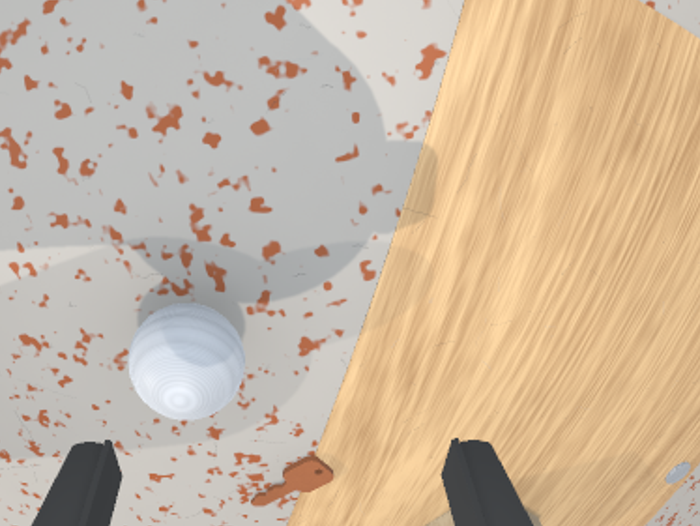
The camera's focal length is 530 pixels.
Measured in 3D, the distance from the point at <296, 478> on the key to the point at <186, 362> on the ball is 4 in.
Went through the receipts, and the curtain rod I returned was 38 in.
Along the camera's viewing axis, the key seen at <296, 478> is 9 in out.
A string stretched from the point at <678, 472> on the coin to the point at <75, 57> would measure 15 in.
